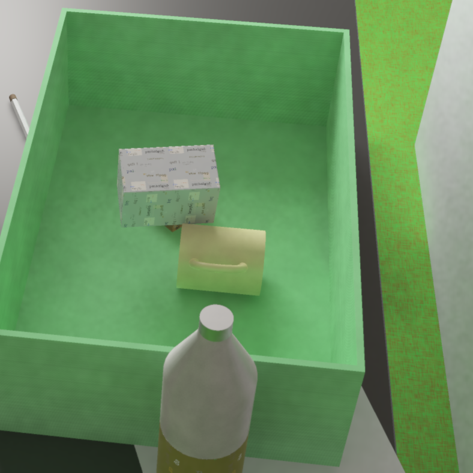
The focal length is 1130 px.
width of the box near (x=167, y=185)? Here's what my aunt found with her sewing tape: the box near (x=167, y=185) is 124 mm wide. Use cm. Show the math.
True size ~ 12.4 cm (from the question)
So the width is 12.4 cm.
